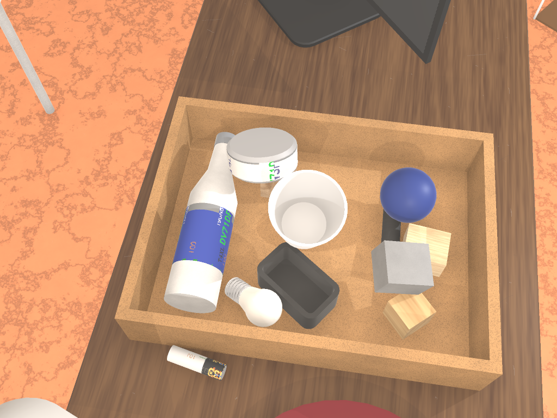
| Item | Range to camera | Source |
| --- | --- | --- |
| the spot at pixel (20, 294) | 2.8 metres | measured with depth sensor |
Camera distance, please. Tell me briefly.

The camera is 2.8 metres from the spot at pixel (20, 294).

